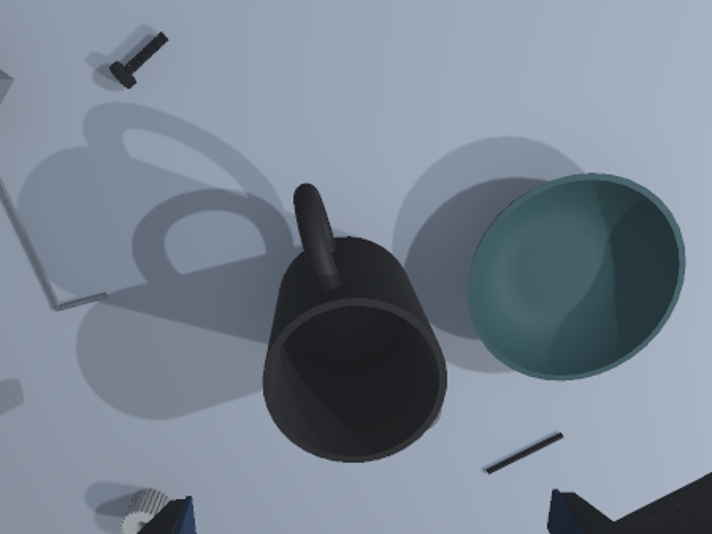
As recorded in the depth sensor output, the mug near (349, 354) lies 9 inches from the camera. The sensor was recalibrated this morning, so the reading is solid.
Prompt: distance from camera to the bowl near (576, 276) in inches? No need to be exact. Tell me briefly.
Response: 9 inches from the camera.

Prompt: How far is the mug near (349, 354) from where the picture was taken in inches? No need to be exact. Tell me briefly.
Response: I'll go with the given 9 inches.

